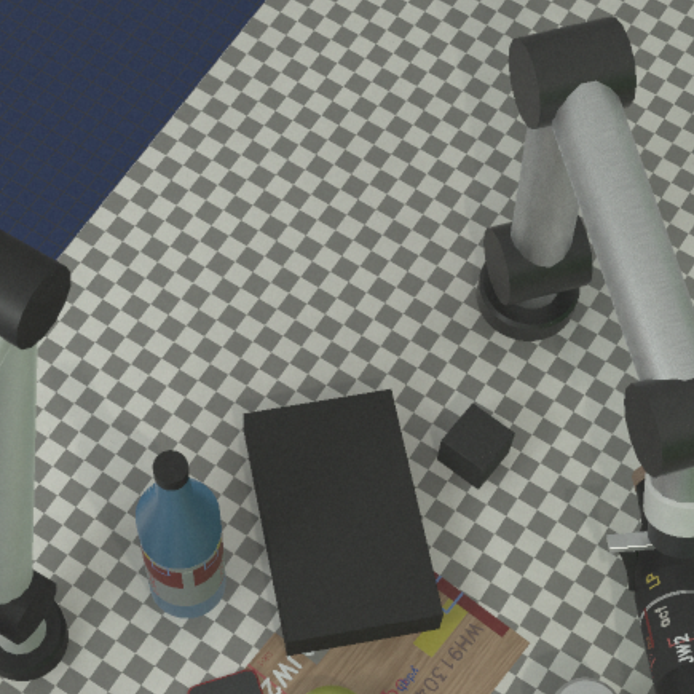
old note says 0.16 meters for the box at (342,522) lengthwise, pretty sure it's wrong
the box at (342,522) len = 0.25 meters
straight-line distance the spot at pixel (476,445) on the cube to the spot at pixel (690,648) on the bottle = 0.33 meters
